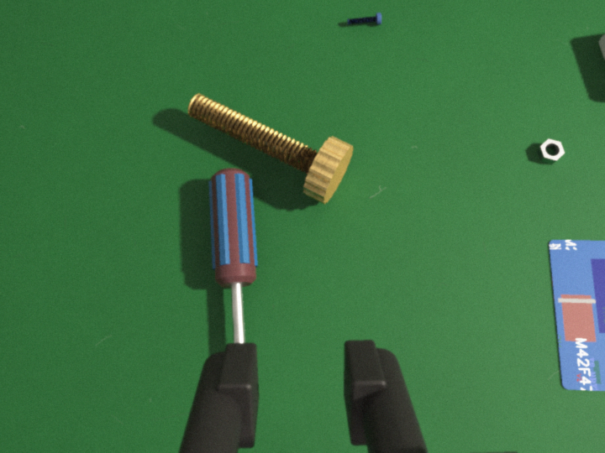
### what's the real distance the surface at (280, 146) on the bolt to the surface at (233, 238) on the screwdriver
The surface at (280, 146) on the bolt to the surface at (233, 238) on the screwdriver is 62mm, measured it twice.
62mm

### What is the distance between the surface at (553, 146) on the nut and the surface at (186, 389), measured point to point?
~265mm

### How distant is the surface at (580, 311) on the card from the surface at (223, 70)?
~268mm

